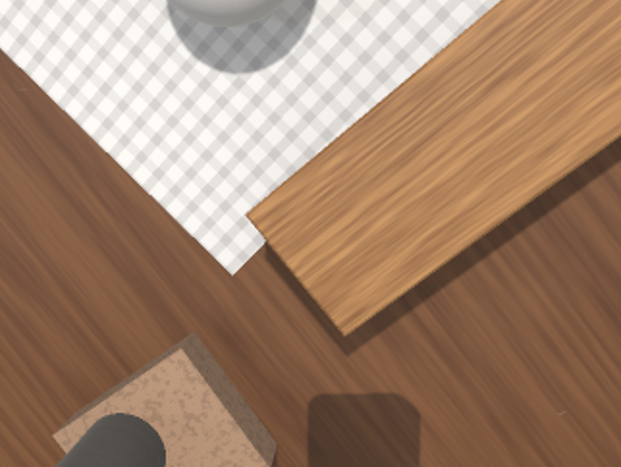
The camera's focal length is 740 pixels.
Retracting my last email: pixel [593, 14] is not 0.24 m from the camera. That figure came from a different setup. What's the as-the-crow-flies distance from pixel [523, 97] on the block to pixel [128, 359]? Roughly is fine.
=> ~0.16 m
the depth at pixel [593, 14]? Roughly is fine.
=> ~0.2 m
